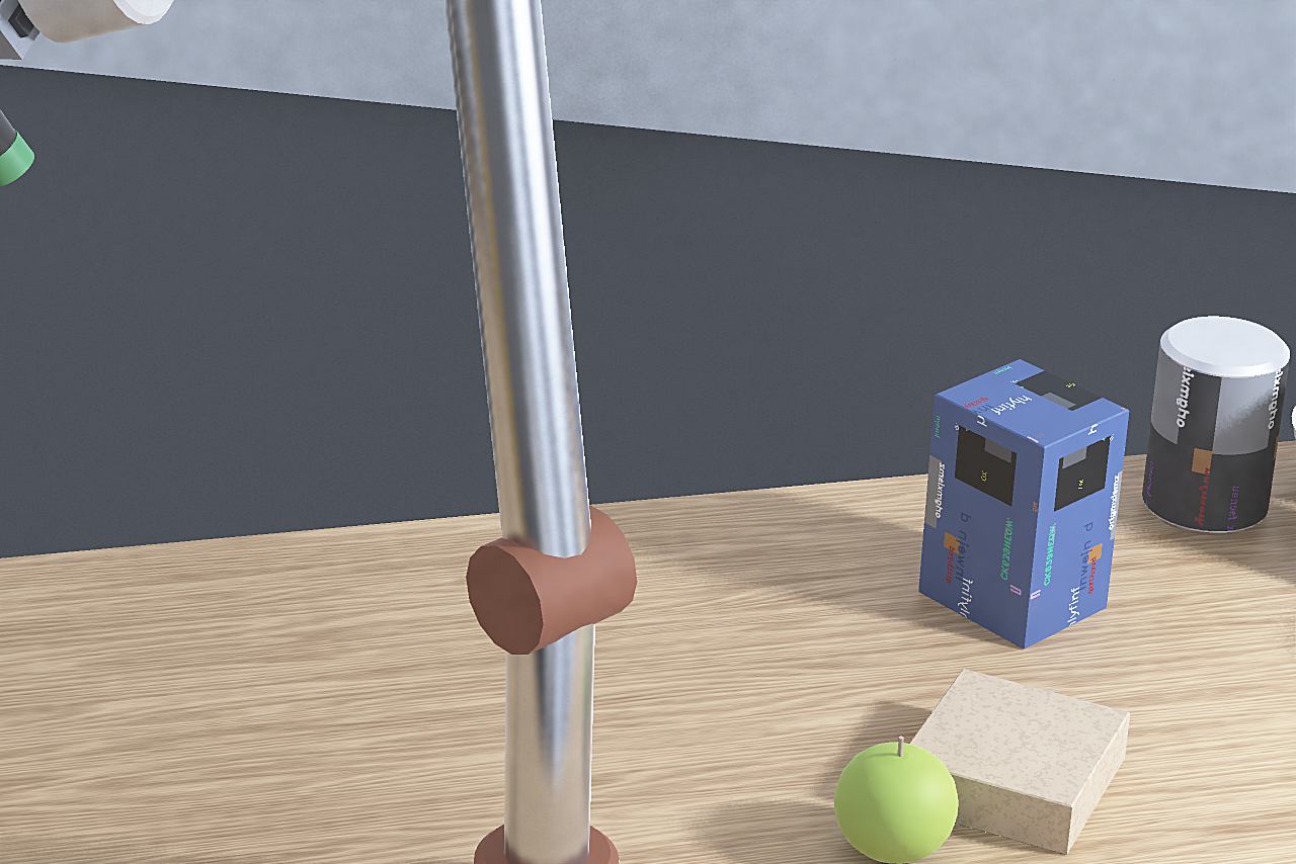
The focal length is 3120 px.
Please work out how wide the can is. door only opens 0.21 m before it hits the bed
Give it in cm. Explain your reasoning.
Depth: about 180.2 cm
Edge pixels: (1151, 416), (1278, 434)
Apparent size = sqrt((1278 - 1151)^2 + (434 - 416)^2) = 128 px
Actual size = depth * apparent size / focal length = 180.2 * 128 / 3120 = 7.4 cm
